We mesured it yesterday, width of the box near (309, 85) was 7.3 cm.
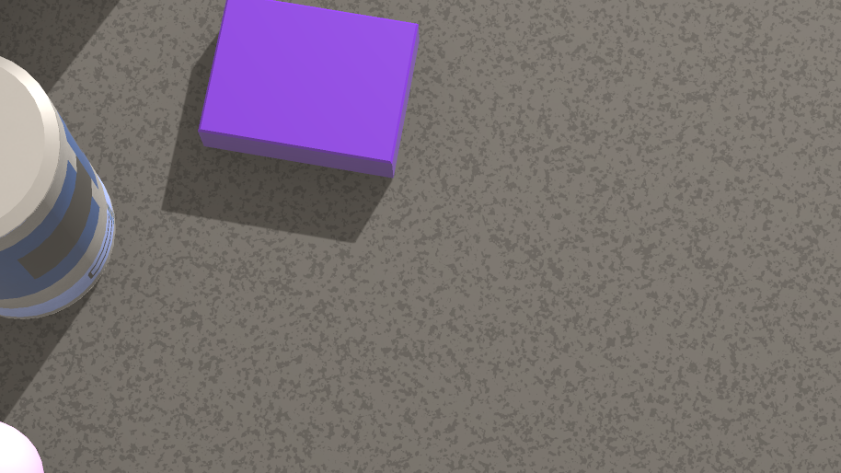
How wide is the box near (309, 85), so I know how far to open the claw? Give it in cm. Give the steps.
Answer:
Physical span = 7.3 cm (from the question)
So the width is 7.3 cm.
